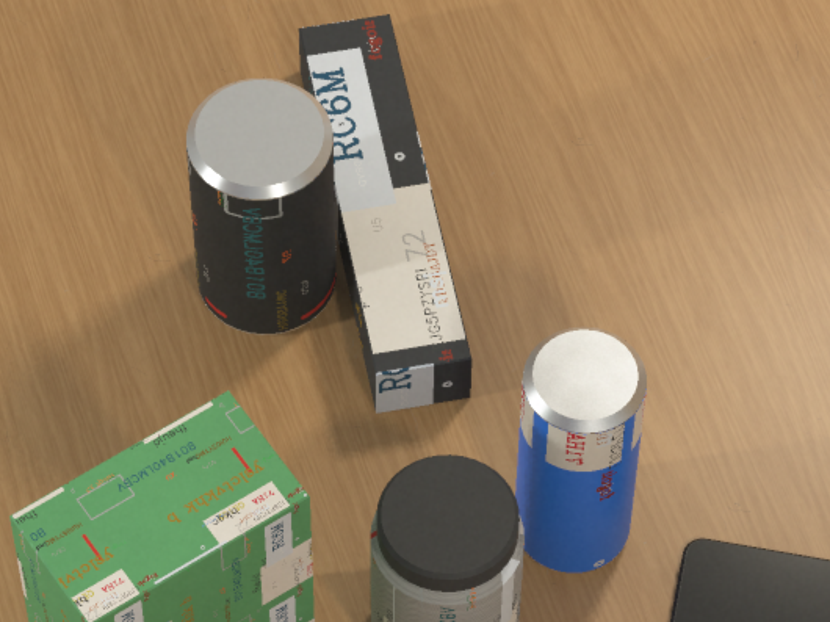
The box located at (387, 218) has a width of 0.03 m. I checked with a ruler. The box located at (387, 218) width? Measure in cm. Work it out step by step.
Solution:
Physical size = 3.0 cm (as stated)
There's nothing to calculate: the width is 3.0 cm.
